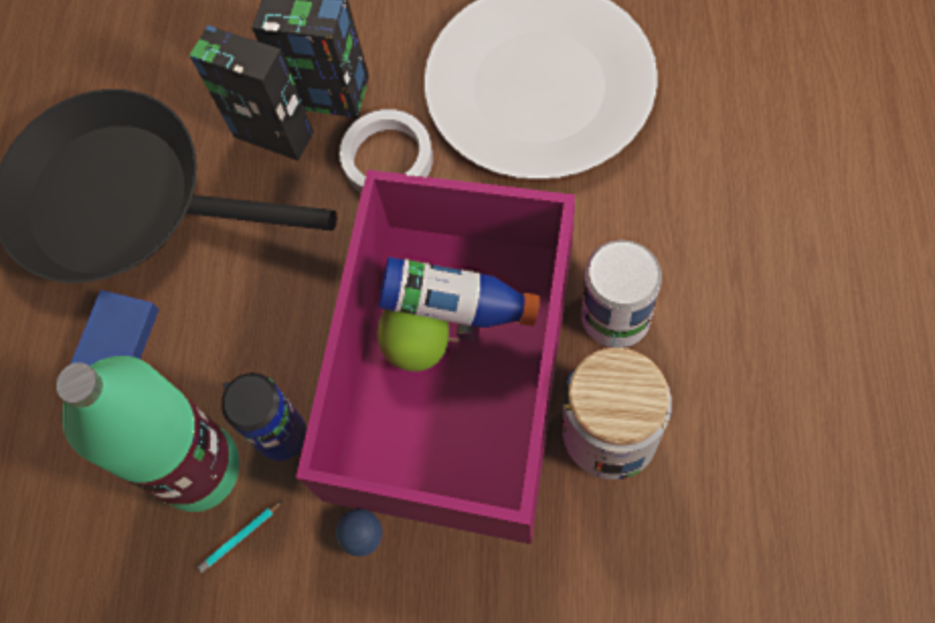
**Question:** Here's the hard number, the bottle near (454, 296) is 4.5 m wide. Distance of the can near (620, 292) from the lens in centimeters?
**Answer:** 93.5 centimetres

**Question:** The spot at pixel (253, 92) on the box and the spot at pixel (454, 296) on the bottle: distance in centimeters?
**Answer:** 29.1 centimetres

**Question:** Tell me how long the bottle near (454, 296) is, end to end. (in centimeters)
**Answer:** 14.5 centimetres

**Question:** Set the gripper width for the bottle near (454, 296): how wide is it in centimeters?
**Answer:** About 4.5 centimetres, going by the photo. Is 4.5 m a typo?

